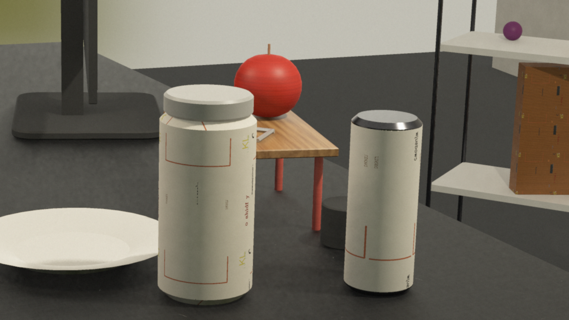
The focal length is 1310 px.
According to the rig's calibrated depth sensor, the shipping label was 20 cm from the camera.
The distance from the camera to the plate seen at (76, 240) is 108 cm.
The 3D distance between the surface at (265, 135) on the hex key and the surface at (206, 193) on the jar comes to 21.9 cm.
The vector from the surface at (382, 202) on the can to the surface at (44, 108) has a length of 68.8 cm.
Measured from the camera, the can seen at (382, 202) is 96.3 cm away.
